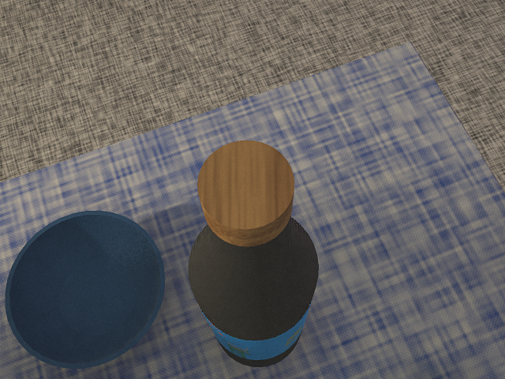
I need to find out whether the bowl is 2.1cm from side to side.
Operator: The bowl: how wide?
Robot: around 10.3cm
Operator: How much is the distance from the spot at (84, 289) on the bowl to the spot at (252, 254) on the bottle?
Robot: around 23.7cm
